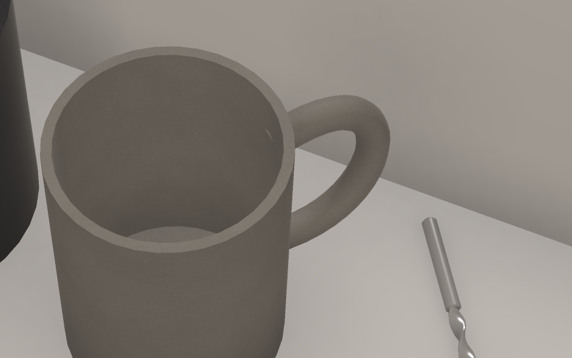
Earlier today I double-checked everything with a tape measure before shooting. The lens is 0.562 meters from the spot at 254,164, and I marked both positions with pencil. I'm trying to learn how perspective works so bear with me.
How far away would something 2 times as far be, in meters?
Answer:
1.124
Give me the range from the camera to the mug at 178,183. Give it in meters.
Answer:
0.592
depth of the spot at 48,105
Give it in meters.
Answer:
0.647
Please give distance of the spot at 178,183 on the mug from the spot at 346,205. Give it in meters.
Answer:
0.057
